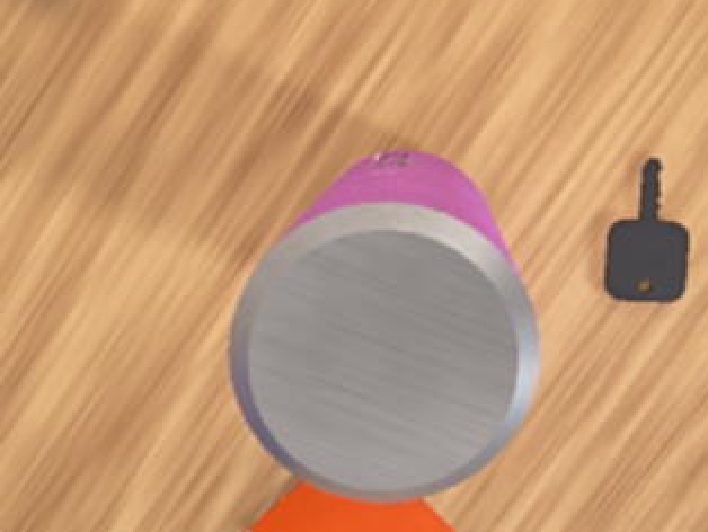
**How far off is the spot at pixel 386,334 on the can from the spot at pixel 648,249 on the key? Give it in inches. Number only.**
5.9

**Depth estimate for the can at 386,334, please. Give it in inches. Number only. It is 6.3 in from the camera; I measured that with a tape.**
6.3

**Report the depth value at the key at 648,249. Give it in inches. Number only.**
11.2

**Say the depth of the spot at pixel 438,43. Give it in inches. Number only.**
11.1

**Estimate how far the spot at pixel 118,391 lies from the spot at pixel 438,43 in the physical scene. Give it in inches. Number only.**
5.7

